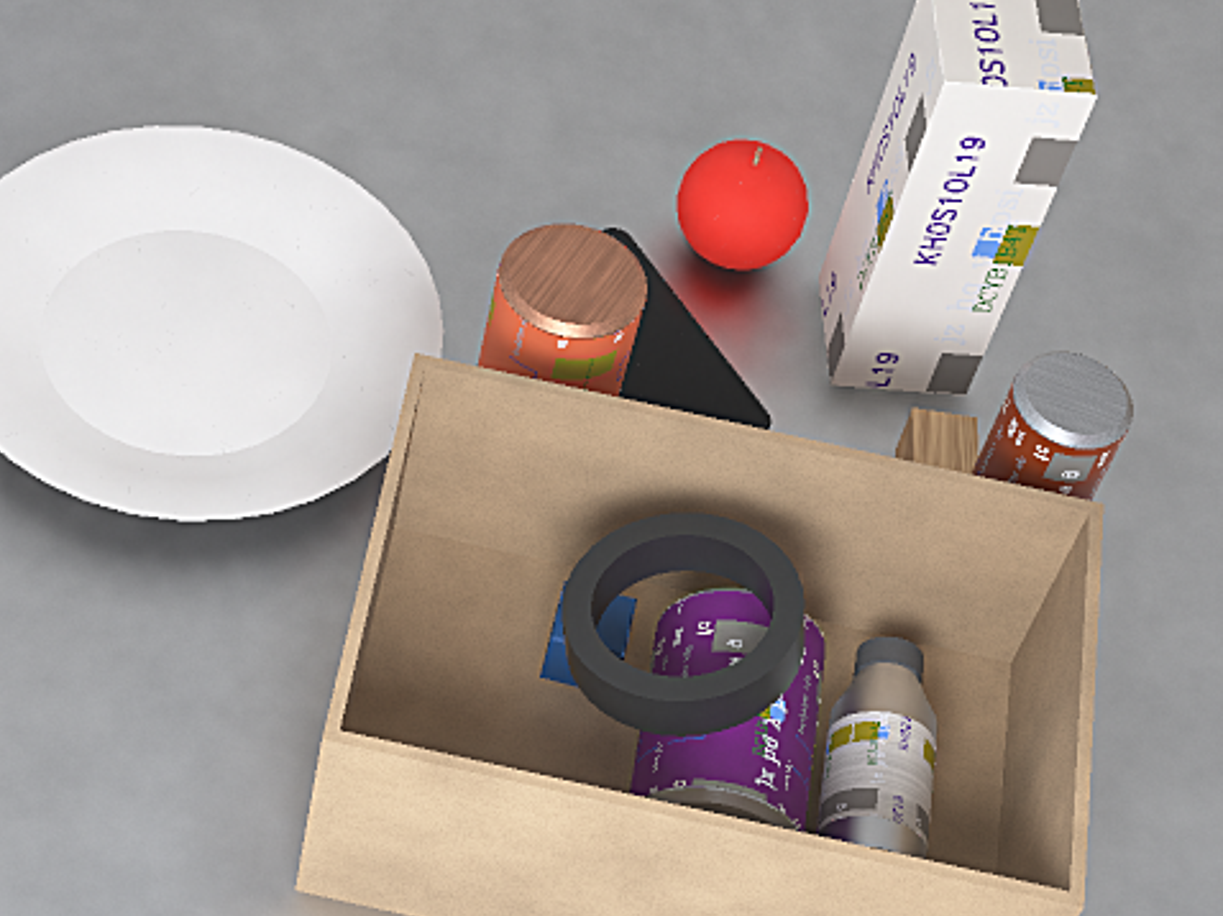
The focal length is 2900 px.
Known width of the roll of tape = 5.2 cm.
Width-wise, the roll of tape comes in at 5.2 cm.
